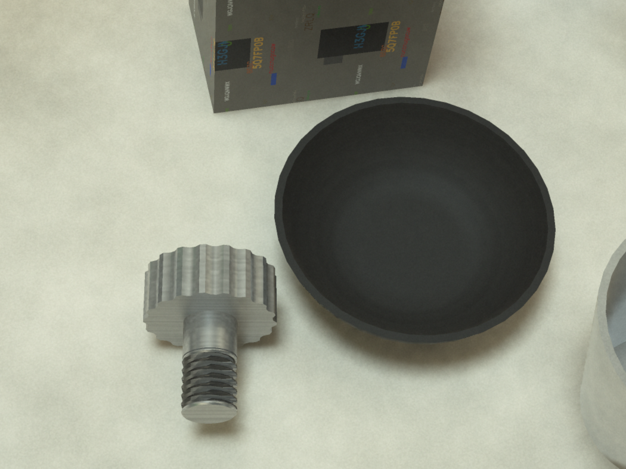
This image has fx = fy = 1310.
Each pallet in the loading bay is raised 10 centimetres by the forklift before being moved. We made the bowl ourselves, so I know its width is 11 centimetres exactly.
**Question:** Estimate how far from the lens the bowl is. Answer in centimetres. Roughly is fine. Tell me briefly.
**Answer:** The depth is 54 centimetres.

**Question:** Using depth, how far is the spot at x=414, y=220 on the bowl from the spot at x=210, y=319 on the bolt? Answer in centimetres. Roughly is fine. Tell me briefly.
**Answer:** It comes to 11 centimetres.

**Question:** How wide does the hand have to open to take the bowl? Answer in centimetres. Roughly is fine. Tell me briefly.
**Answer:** 11 centimetres

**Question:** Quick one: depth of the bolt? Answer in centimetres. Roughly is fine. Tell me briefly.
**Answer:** The camera is 47 centimetres from the bolt.

